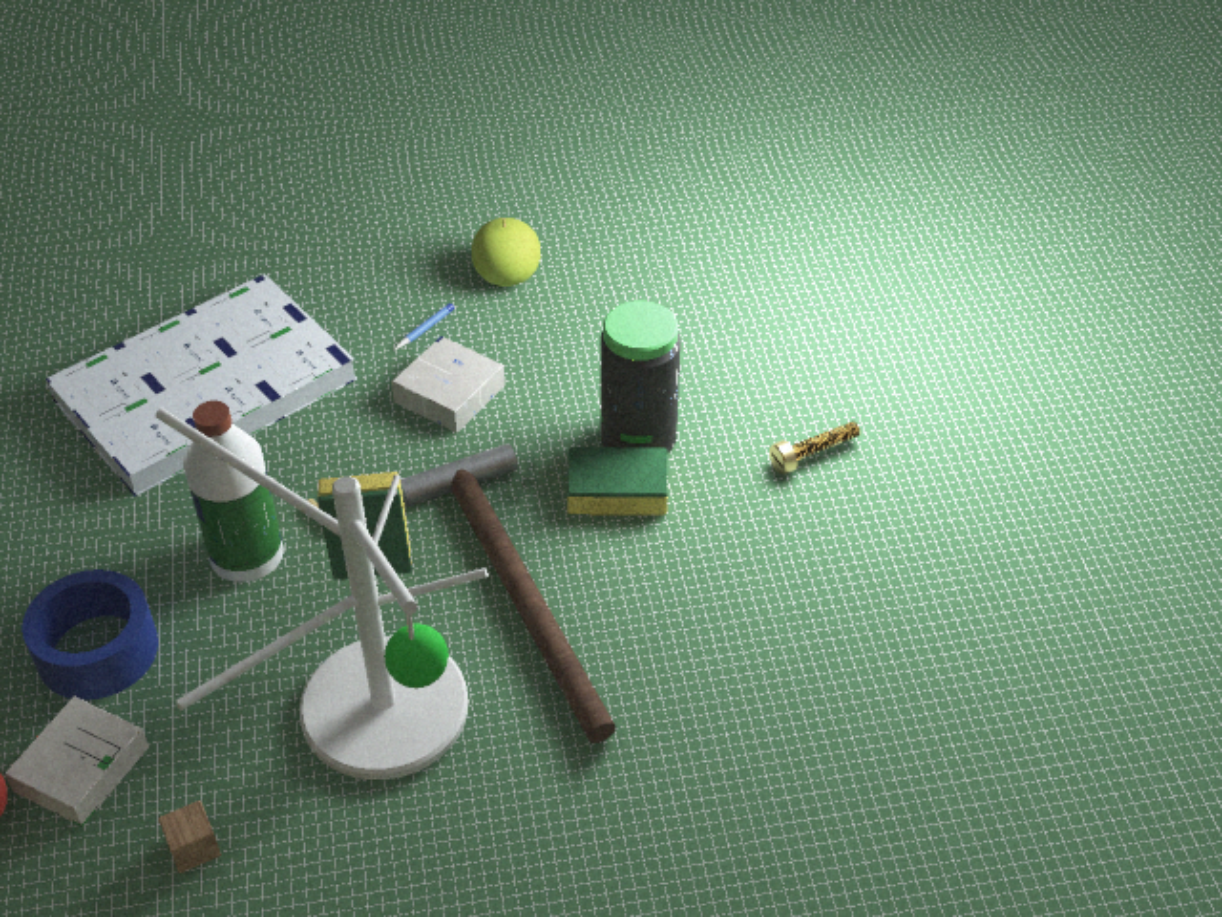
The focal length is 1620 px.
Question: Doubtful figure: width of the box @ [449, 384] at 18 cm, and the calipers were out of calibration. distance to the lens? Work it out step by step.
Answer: Actual size ≈ 8.4 cm
Opposite edges: (411, 364), (486, 402)
Size in the image = √((486 - 411)² + (402 - 364)²) = 84 px
Depth = focal length × actual size / size in the image = 1620 × 8.4 / 84 = 162.0 cm
